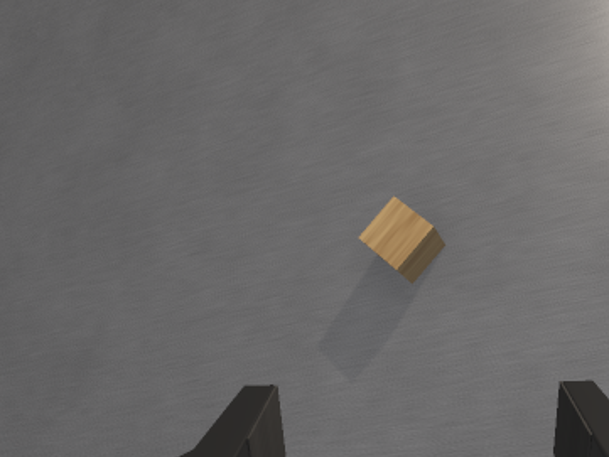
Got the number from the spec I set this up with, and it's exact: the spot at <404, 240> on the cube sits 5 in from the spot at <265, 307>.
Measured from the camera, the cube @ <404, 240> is 12 in away.
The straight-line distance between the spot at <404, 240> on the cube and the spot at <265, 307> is 5 in.
